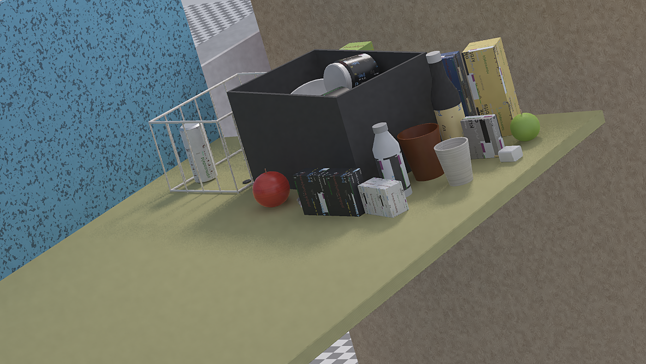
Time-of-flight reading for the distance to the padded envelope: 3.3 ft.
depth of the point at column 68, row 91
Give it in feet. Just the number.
17.4
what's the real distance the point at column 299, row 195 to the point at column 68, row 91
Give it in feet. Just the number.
2.2
